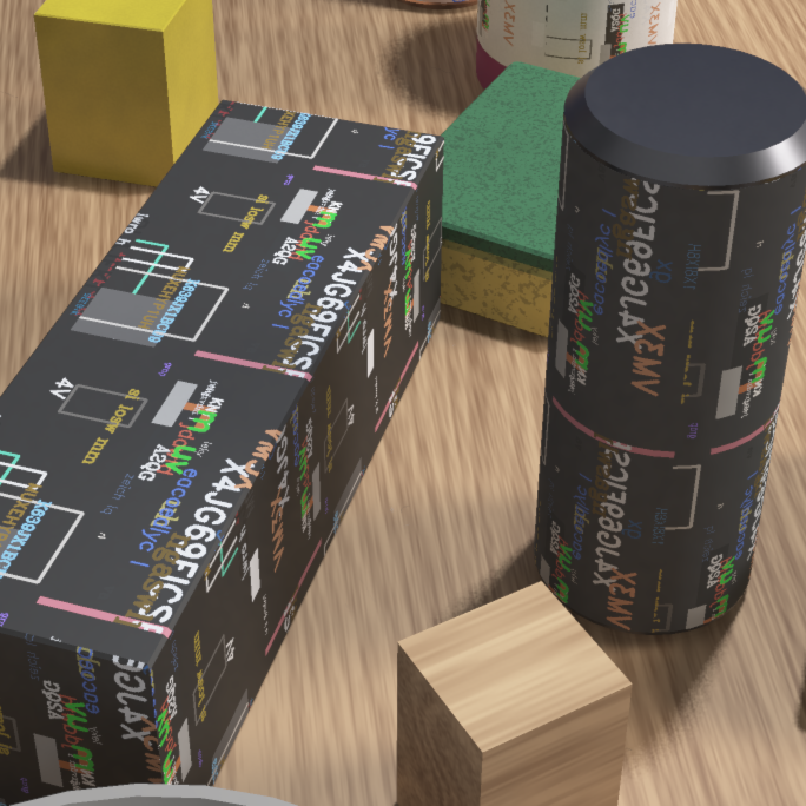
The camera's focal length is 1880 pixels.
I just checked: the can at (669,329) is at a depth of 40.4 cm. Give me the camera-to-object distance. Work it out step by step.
Depth = 40.4 cm (your figure)
So the depth is 40.4 cm.
